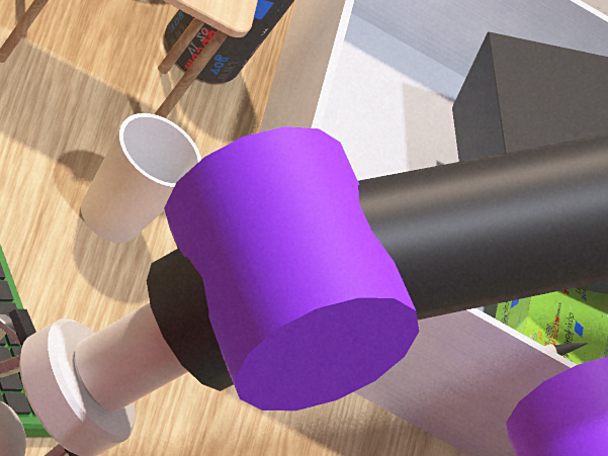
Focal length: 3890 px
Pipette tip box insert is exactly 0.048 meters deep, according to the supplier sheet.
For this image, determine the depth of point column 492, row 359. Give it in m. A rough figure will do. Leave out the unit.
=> 2.8
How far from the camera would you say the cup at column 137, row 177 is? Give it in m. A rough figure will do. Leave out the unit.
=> 2.7
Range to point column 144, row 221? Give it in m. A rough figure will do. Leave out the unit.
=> 2.8
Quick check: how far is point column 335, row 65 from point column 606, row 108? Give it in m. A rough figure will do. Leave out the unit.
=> 0.2
